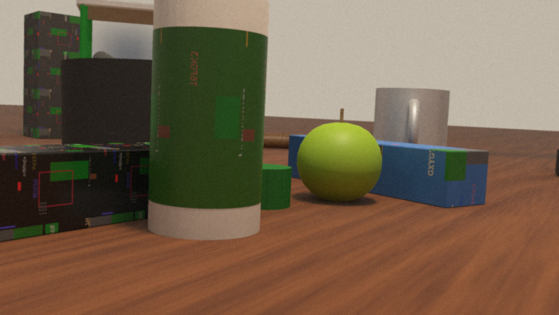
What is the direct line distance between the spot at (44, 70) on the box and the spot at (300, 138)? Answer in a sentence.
I'd say 22.2 inches.
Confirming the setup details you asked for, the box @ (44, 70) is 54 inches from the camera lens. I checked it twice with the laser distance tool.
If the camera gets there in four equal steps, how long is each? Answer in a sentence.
That would be 13.5 inches.
